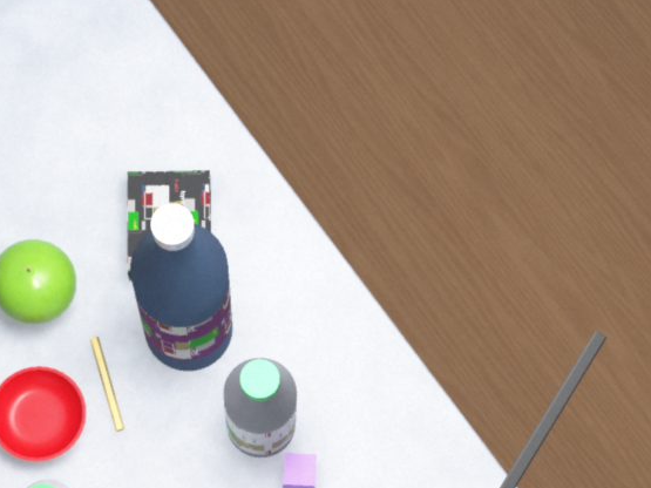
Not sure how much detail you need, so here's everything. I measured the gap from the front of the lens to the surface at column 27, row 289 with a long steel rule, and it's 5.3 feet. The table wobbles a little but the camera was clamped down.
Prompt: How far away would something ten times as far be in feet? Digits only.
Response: 53

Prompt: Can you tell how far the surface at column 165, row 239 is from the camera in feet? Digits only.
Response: 4.6

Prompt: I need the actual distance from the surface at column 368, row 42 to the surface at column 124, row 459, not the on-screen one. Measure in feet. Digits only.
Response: 3.4

